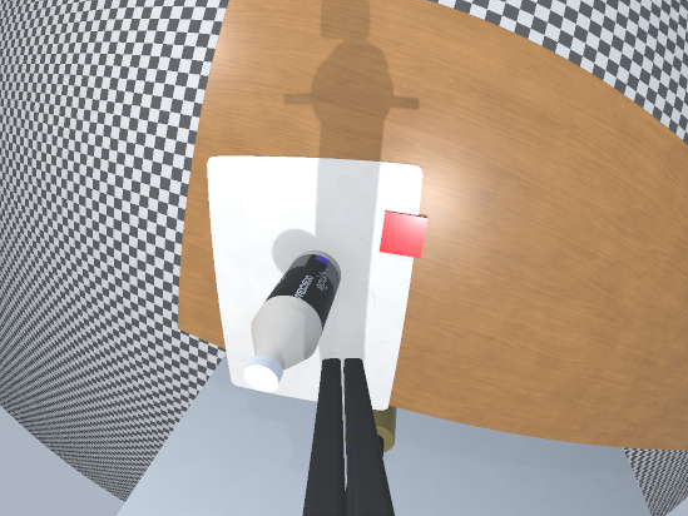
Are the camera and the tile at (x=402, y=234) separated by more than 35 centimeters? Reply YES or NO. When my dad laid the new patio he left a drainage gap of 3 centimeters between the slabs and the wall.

YES

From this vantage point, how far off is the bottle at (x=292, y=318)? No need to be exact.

30 centimeters

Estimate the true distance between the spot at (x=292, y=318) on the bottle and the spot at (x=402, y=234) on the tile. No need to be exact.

18 centimeters

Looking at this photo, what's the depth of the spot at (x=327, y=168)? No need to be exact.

40 centimeters

